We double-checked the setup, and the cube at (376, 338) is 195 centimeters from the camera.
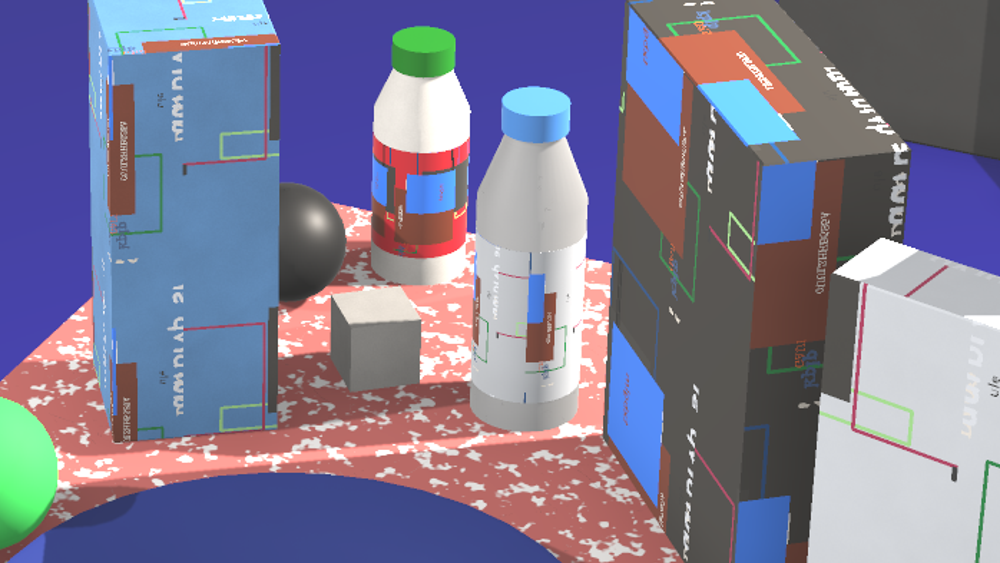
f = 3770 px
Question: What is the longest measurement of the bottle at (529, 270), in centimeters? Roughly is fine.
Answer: about 18 centimeters

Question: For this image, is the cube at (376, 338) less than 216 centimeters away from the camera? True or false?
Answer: true

